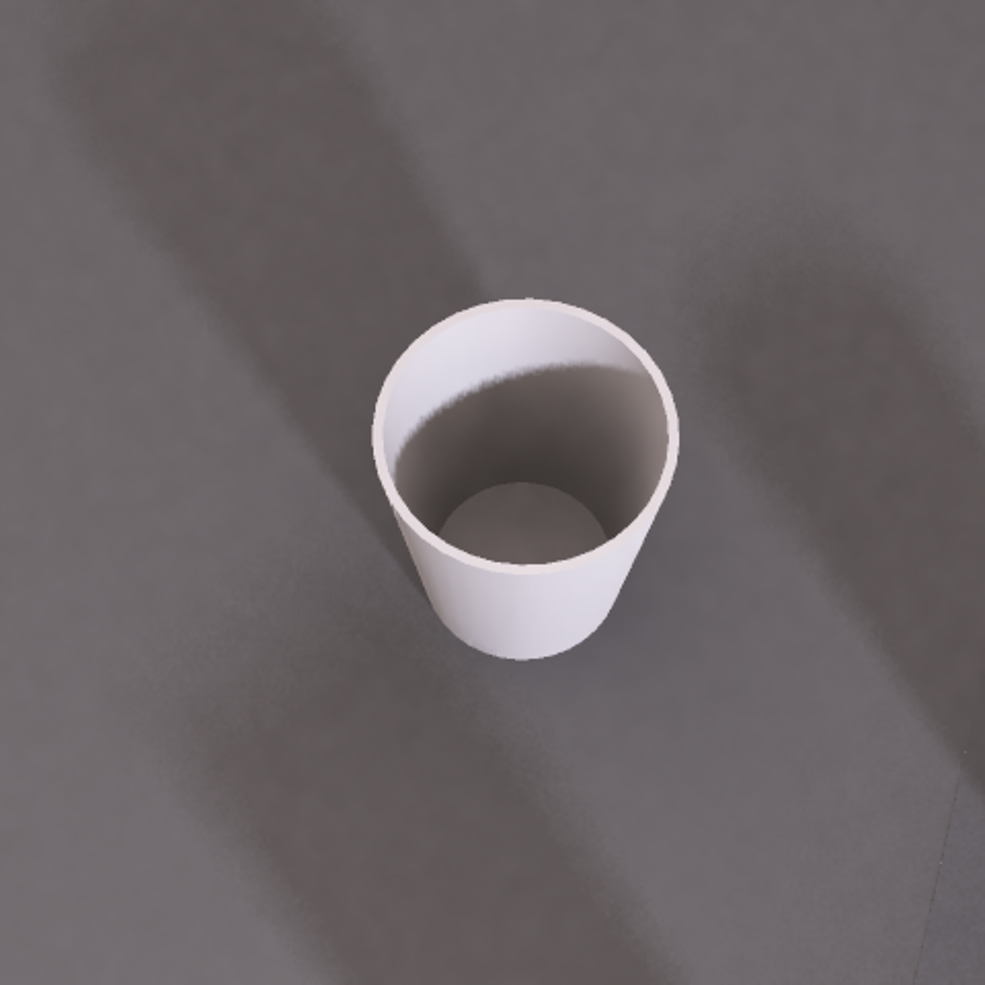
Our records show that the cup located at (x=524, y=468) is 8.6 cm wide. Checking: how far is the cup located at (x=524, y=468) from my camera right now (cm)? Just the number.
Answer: 103.8
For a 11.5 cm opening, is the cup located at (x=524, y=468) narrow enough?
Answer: Yes.
